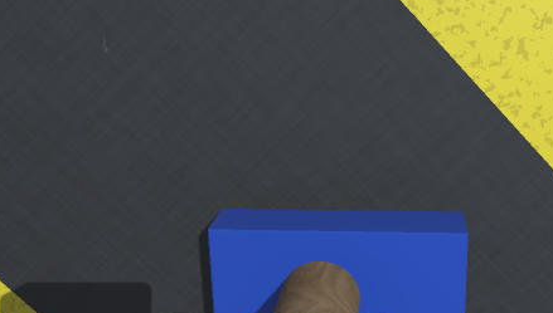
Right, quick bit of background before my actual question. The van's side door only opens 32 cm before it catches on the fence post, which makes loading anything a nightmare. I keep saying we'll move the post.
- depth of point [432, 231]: 27.3 cm
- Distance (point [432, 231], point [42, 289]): 18.6 cm
